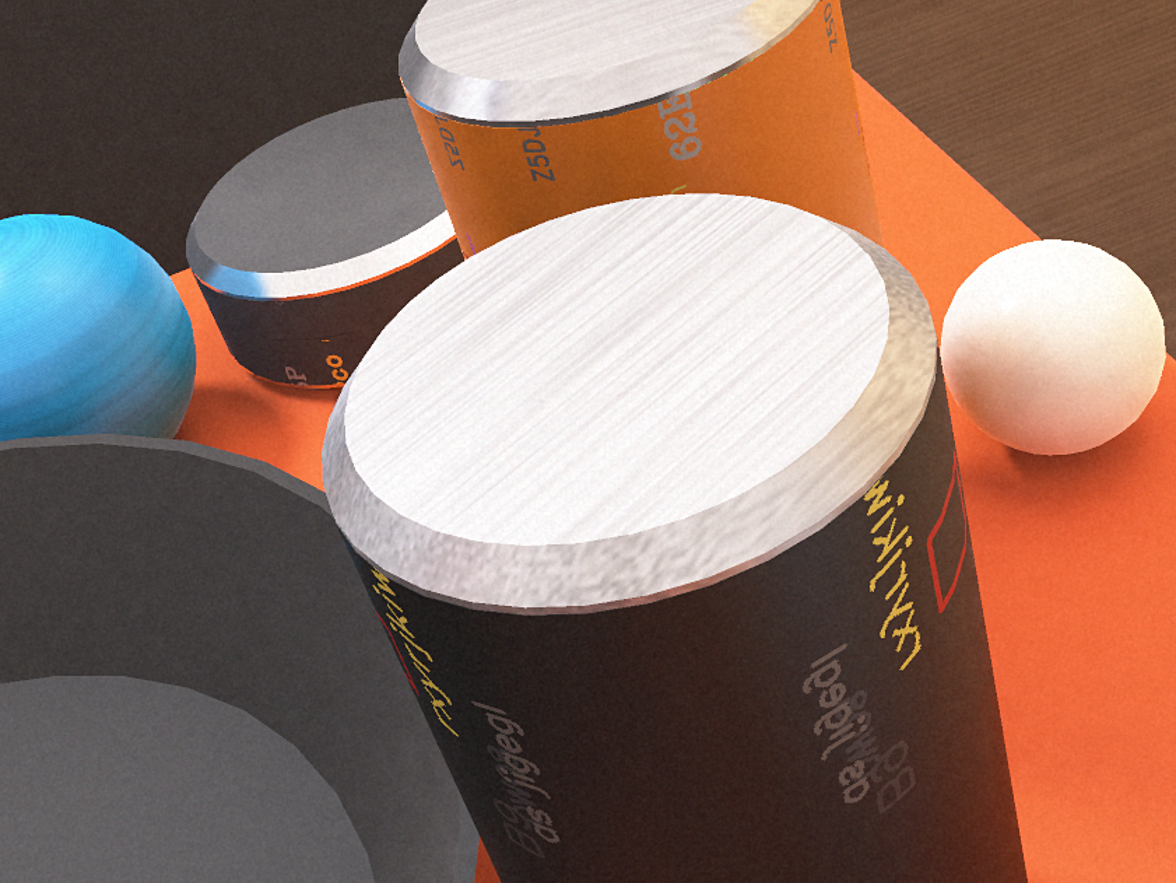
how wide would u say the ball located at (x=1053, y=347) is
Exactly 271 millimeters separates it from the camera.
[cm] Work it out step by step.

Distance ≈ 27.1 cm (your figure)
Endpoints: (975, 425), (1130, 269)
Span in the image = √((1130 − 975)² + (425 − 269)²) = 220 px
Focal length ≈ 1700 px
Real span = distance × span in the image ÷ focal length = 27.1 × 220 ÷ 1700 = 3.5 cm
